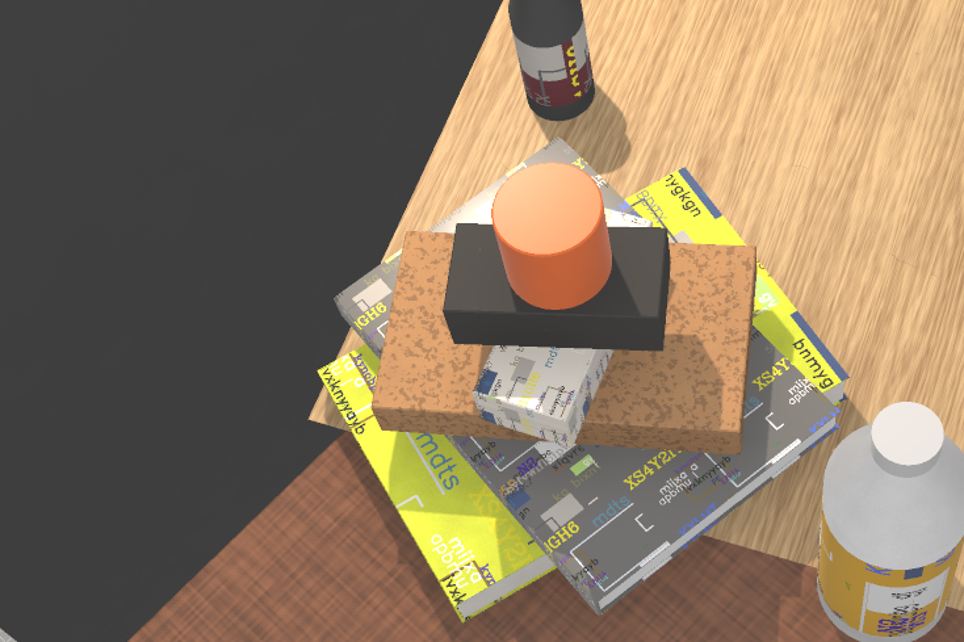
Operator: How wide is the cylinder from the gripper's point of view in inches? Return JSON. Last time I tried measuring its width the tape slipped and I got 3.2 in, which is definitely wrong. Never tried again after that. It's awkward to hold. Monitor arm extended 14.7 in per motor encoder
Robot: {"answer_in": 2}
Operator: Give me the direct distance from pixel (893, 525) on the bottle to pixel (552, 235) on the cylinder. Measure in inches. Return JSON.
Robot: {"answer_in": 8}
